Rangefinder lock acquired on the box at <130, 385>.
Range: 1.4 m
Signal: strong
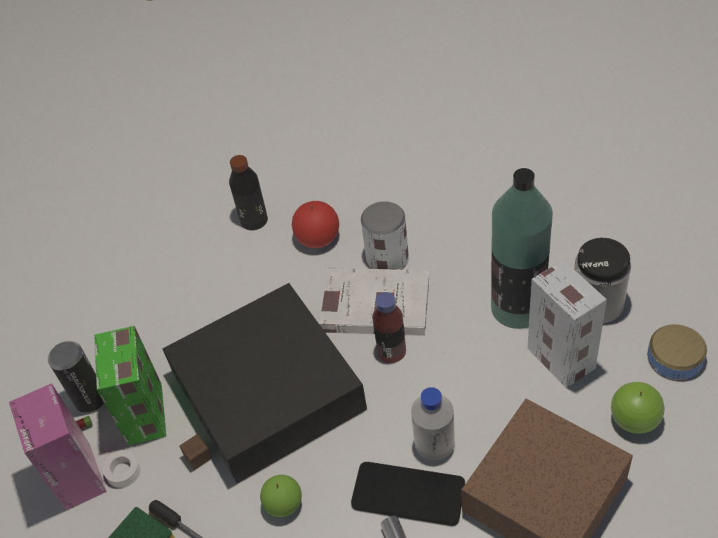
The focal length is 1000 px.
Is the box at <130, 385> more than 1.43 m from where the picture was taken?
No
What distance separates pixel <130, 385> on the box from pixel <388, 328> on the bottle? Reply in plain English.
0.38 m
